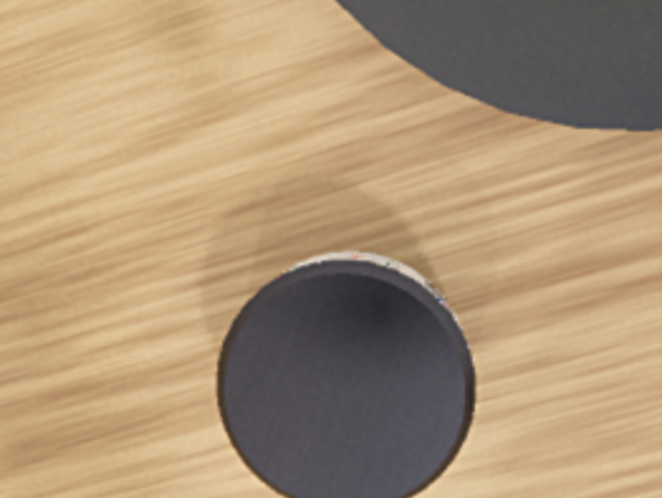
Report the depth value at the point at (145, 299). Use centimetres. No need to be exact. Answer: around 24 centimetres
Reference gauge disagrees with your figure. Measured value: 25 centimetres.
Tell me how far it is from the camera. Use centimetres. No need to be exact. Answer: 25 centimetres
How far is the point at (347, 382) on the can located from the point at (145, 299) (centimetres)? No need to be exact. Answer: around 9 centimetres
